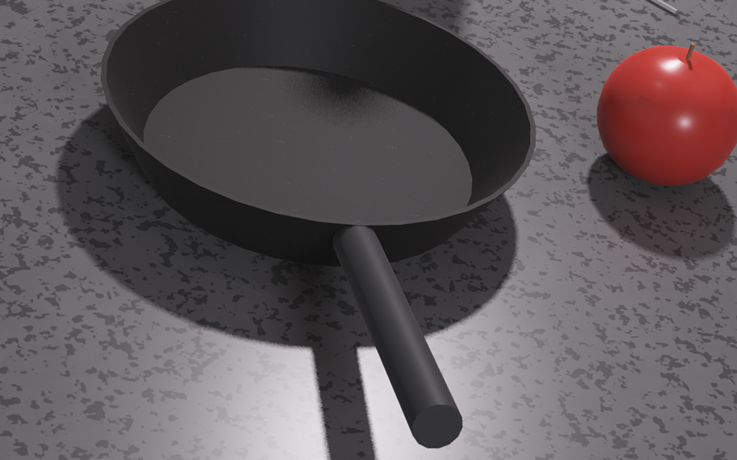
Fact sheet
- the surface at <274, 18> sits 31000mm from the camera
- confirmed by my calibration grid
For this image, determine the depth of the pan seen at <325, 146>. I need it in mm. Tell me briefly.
Roughly 998mm from the viewpoint.

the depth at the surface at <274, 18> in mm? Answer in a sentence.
It looks closer to 1055mm, so I'd double-check that 31000mm.

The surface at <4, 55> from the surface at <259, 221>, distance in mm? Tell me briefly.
roughly 231mm

